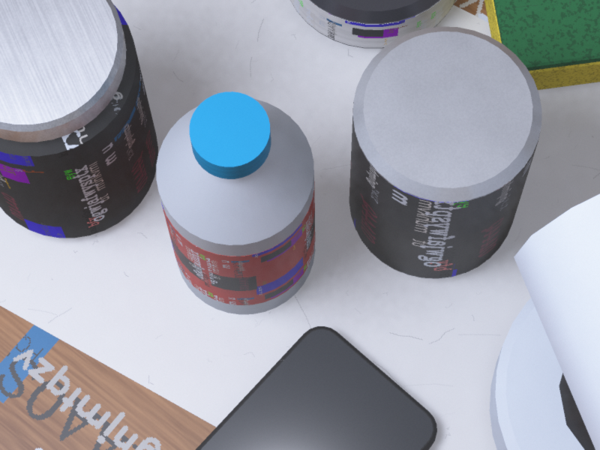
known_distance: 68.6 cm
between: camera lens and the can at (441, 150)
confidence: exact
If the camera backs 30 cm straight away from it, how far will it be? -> Going by the figure you gave, it's 98.6 cm.
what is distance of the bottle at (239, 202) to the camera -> 67.4 cm.
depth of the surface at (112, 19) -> That's 68.7 cm.
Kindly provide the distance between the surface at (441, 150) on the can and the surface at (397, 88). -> It comes to 3.1 cm.
